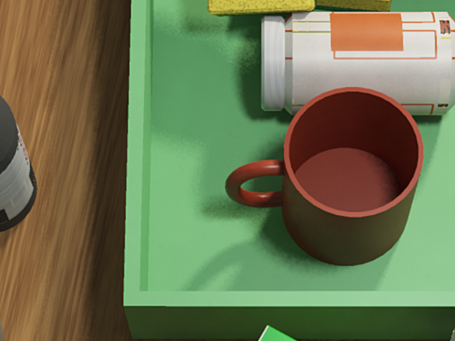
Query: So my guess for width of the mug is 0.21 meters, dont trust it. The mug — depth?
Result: 1.064 meters
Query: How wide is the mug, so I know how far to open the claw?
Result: 0.097 meters
